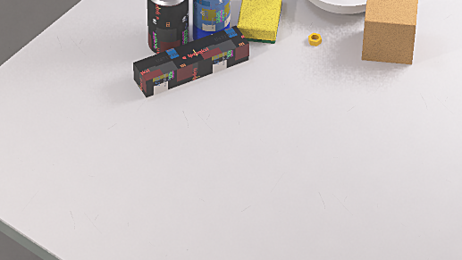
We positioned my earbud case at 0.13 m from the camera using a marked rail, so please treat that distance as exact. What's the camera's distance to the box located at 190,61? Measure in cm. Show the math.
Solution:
Real size ≈ 5.7 cm
Opposite edges: (185, 44), (197, 78)
Apparent size = sqrt((197 - 185)^2 + (78 - 44)^2) = 36 px
Focal length ≈ 2070 px
Distance from the camera = focal length * real size / apparent size = 2070 * 5.7 / 36 = 327.8 cm
